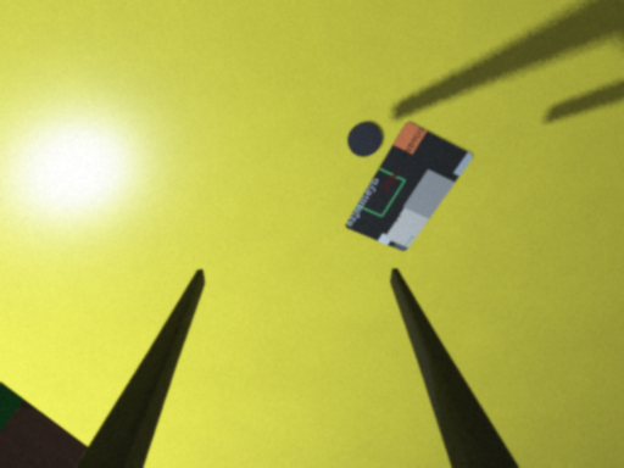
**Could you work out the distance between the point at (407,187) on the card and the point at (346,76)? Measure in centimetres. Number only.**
8.6

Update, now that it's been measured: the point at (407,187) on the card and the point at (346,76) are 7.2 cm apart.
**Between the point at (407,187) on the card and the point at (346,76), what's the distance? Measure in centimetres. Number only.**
7.2

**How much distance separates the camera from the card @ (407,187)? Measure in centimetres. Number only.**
21.7

